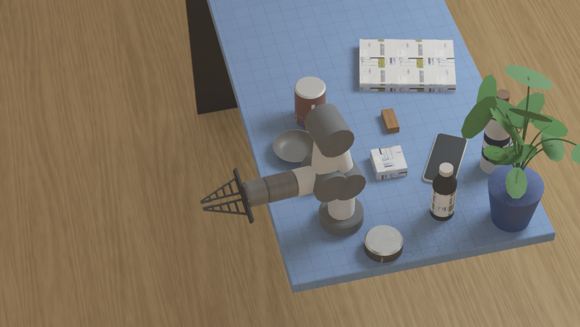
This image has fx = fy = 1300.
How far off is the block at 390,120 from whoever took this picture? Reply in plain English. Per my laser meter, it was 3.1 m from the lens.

The camera sees the block at 390,120 at a depth of 3.1 m.

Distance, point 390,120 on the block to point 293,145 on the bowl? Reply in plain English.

As the crow flies, point 390,120 on the block to point 293,145 on the bowl is 0.24 m.

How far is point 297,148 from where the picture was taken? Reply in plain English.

The scene depth at point 297,148 is 3.07 m.

